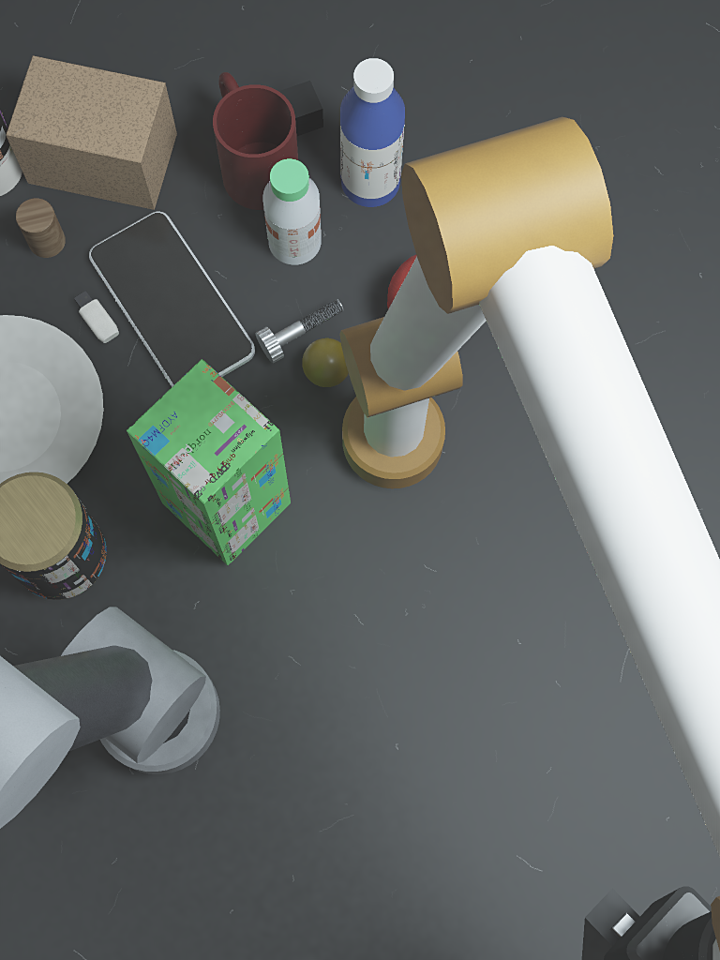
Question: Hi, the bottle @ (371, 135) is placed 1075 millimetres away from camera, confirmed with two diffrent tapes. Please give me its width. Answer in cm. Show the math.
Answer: Depth: about 107.5 cm, as given
Endpoints: (340, 132), (403, 132)
Span in the image = 403 - 340 = 63 px
Focal length: about 1360 px
Actual span = depth * span in the image / focal length = 107.5 * 63 / 1360 = 5.0 cm
